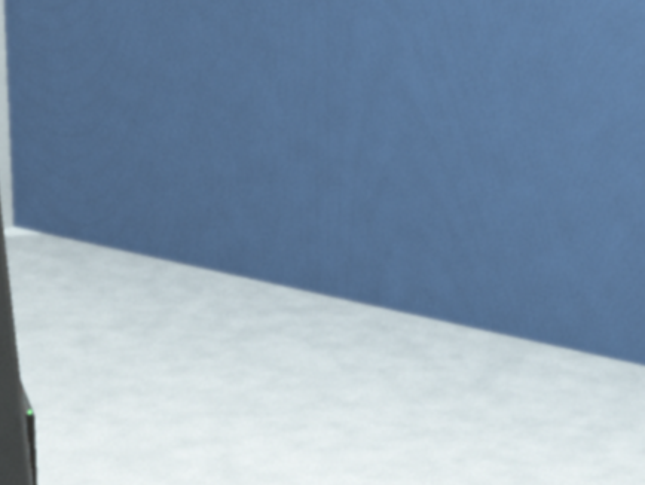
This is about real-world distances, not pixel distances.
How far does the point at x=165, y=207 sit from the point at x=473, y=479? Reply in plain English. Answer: I get 1.72 m.
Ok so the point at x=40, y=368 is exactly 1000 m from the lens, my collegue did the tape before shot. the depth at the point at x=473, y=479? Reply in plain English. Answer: 3.53 m from the camera.
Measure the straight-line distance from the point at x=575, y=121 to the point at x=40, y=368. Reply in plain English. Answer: It's about 1.33 m.
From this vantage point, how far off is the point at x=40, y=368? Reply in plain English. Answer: Roughly 4.17 m. The 1000 m figure must have the wrong number or unit.
